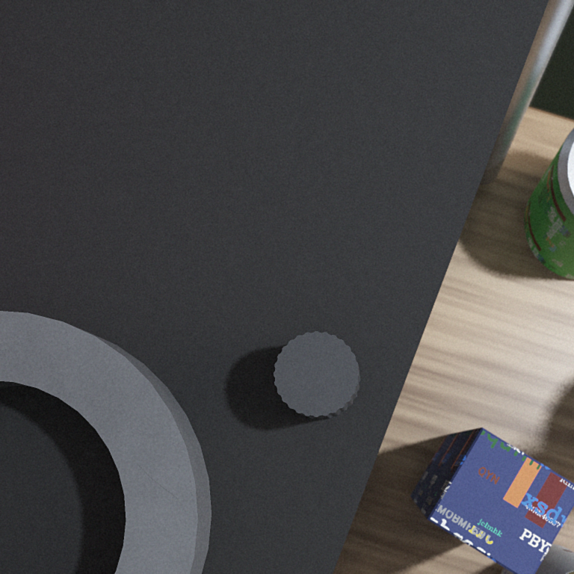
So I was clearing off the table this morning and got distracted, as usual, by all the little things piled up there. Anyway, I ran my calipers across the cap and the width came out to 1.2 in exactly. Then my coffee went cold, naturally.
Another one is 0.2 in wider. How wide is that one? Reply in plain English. That would be 1.4 in.
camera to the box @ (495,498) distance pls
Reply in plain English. Along the camera's viewing axis, the box @ (495,498) is 20.4 in out.
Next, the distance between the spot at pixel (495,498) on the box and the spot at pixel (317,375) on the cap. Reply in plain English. Between the spot at pixel (495,498) on the box and the spot at pixel (317,375) on the cap, the distance is 6.8 in.
